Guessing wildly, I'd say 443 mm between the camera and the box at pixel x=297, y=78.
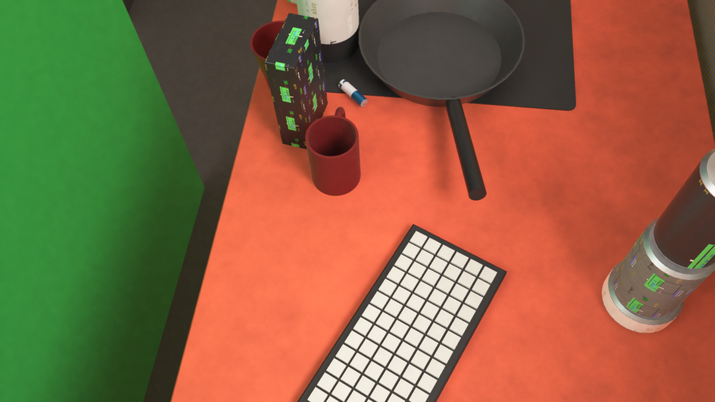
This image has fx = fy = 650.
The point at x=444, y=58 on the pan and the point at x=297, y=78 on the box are 287 mm apart.
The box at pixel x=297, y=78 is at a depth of 788 mm.
